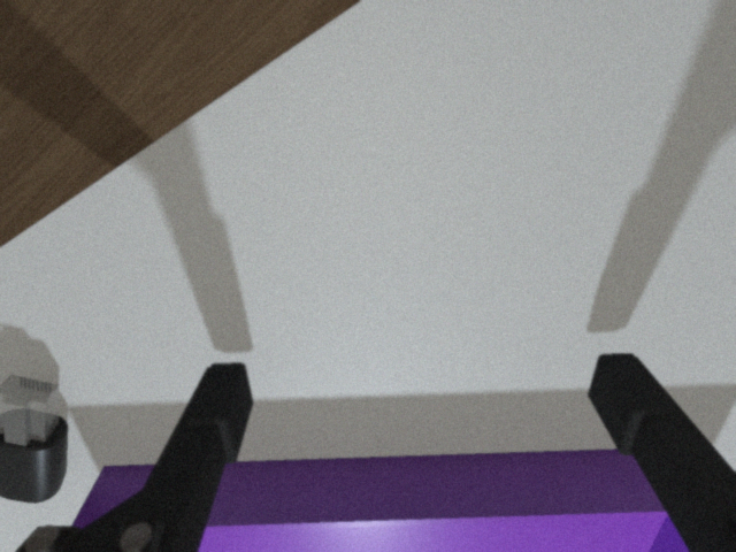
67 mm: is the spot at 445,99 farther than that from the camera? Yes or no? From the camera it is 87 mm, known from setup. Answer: yes
